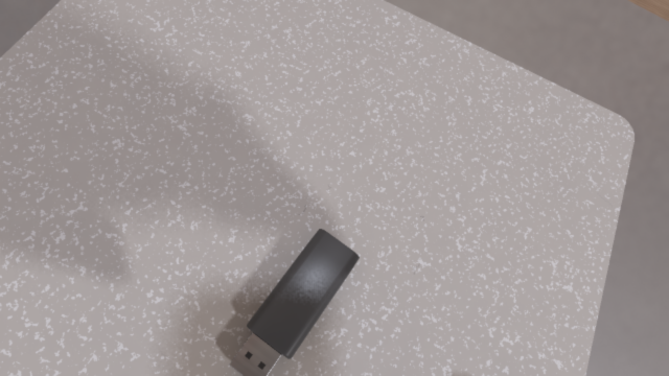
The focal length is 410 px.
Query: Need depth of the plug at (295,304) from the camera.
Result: Maybe 137 millimetres.
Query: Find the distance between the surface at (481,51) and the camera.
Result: Roughly 197 millimetres from the viewpoint.
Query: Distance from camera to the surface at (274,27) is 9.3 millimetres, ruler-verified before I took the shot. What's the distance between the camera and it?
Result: 9.3 millimetres can't be right. It looks like about 185 millimetres.
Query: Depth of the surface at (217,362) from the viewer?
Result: Roughly 135 millimetres.
